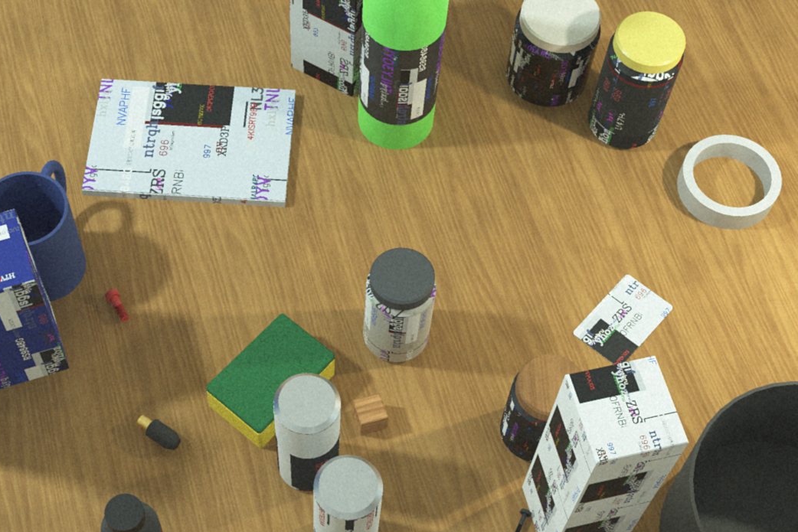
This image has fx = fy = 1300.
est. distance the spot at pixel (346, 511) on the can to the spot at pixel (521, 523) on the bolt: 201 millimeters
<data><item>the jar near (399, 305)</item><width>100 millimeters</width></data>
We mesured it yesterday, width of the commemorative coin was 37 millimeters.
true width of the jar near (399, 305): 100 millimeters
